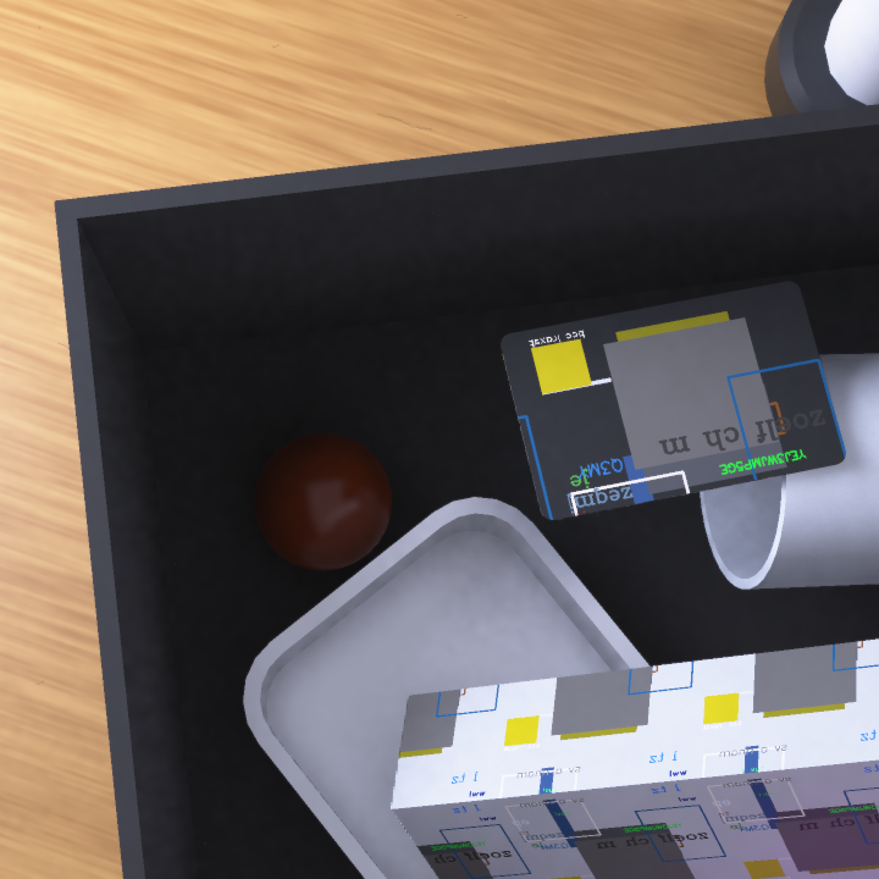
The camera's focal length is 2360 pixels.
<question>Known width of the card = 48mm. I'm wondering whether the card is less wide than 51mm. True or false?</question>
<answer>True</answer>
